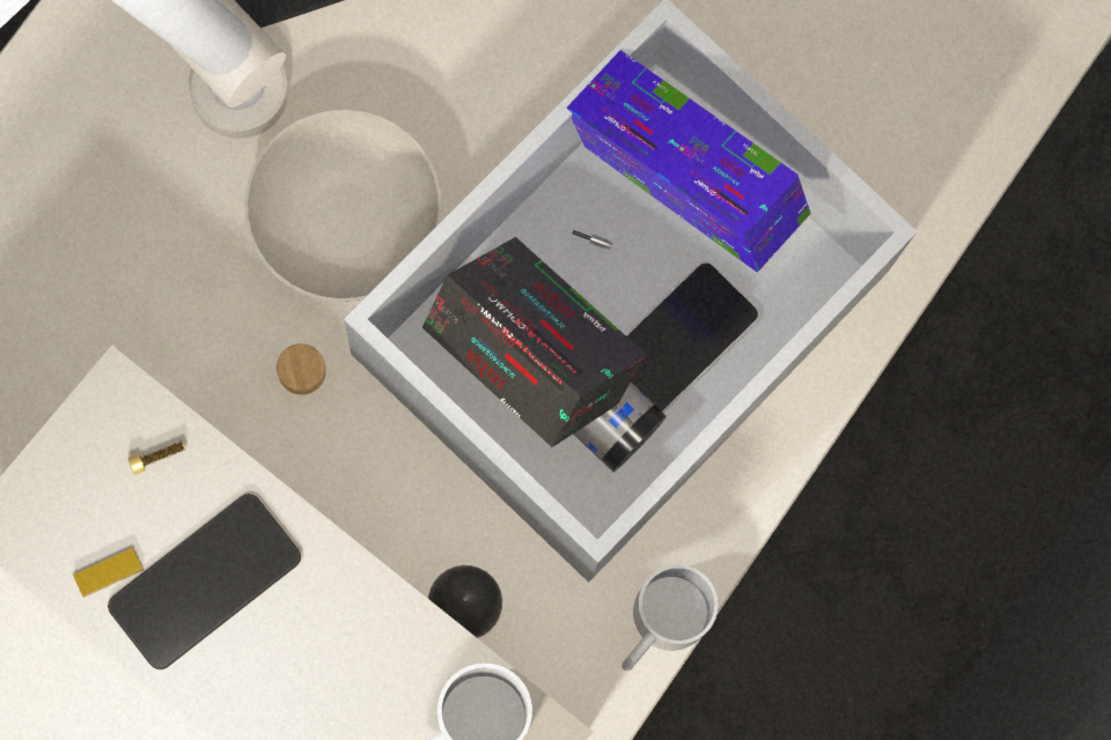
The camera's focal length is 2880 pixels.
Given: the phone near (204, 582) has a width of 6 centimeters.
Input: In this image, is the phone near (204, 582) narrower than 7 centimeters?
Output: yes
